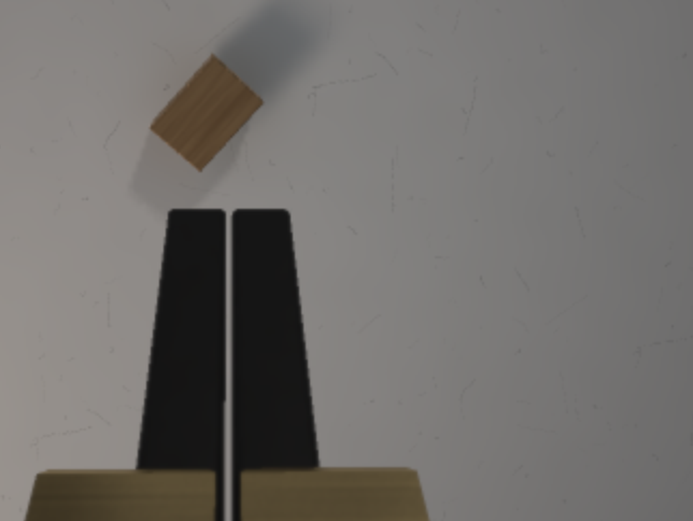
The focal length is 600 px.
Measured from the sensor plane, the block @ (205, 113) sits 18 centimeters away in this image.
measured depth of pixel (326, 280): 23.2 centimeters
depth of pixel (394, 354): 25.2 centimeters
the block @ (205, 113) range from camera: 18 centimeters
